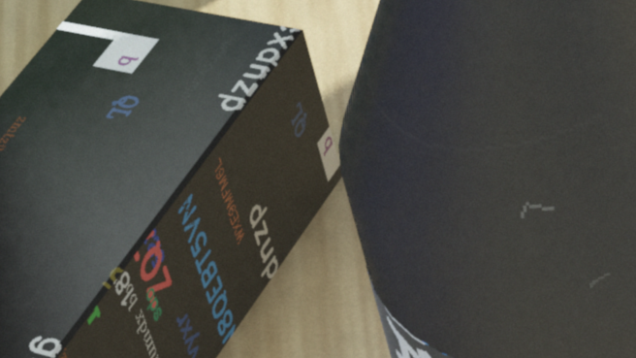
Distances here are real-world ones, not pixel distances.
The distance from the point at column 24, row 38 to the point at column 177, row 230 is 12 cm.
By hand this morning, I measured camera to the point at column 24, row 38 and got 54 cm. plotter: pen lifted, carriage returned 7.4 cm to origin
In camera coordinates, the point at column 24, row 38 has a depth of 54 cm.
